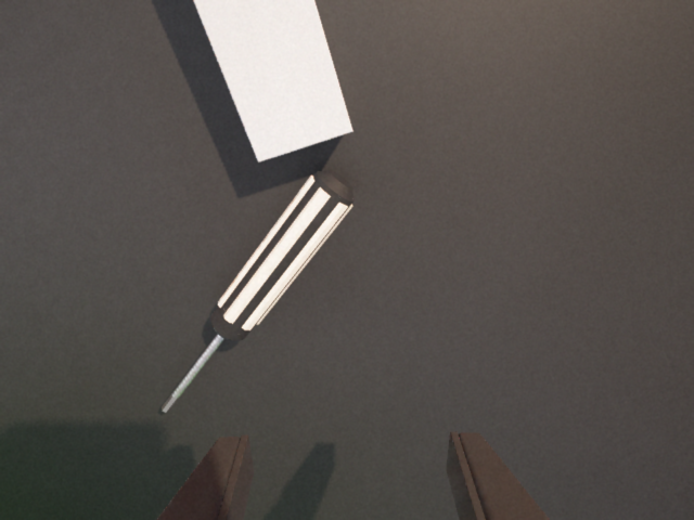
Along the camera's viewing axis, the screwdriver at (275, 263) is 0.143 m out.
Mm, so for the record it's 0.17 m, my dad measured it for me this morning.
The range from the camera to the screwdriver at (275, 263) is 0.17 m.
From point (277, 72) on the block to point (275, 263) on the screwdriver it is 0.071 m.
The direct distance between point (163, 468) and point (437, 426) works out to 0.163 m.
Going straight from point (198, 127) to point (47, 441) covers 0.2 m.
